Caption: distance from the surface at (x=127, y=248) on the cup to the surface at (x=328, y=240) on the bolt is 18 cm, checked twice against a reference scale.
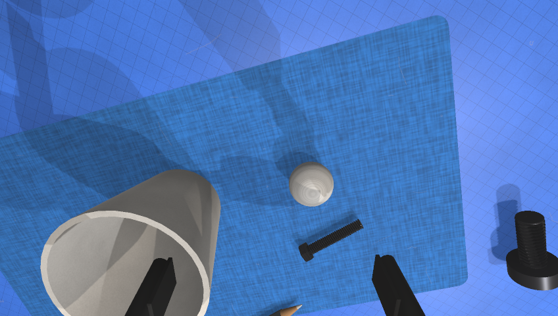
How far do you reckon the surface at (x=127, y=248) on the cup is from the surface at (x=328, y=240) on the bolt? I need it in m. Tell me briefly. According to the information above, 0.18 meters.
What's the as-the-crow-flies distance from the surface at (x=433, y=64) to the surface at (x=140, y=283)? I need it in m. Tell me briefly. 0.298 meters
